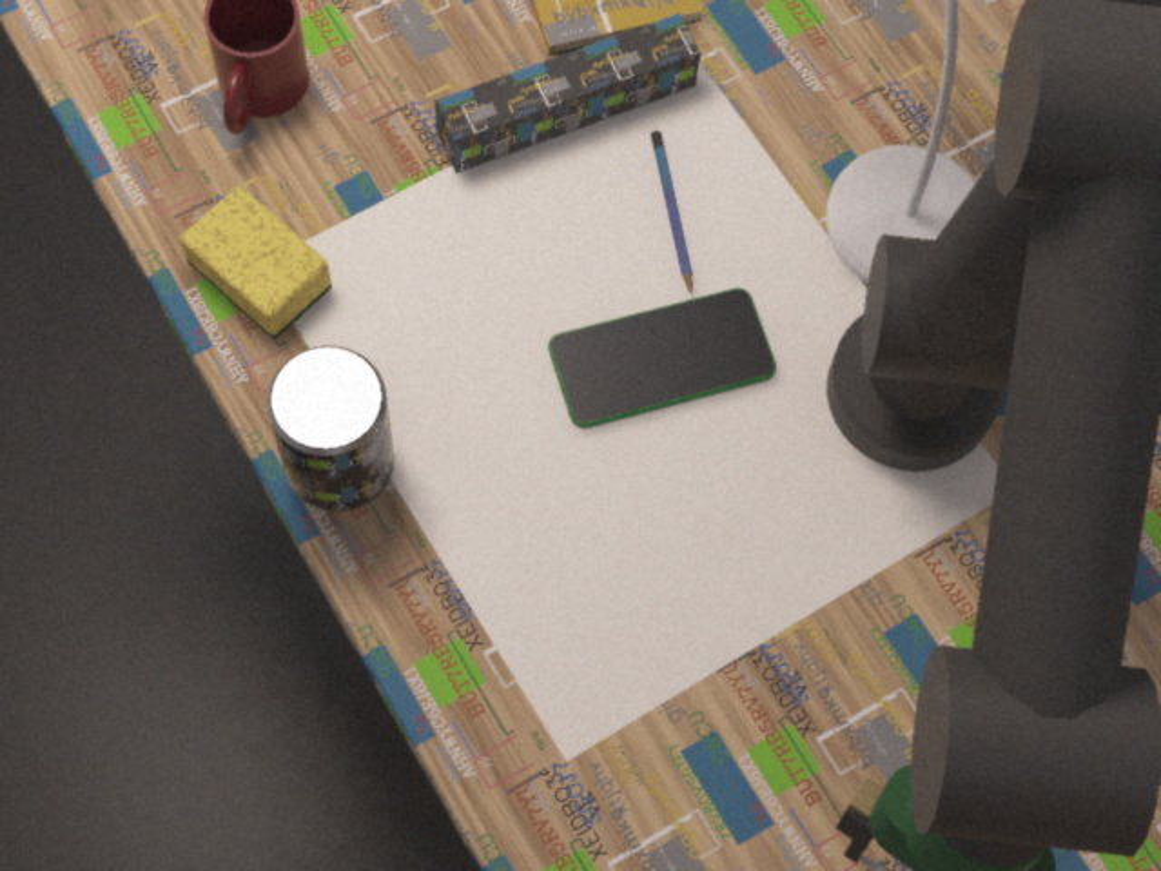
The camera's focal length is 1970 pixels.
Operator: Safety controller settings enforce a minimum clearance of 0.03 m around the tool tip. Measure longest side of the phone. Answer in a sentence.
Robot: I'd put the phone at 0.15 m.
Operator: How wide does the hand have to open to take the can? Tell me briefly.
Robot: Somewhere near 0.07 m.
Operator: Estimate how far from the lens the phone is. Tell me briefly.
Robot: Looks like 1.35 m.
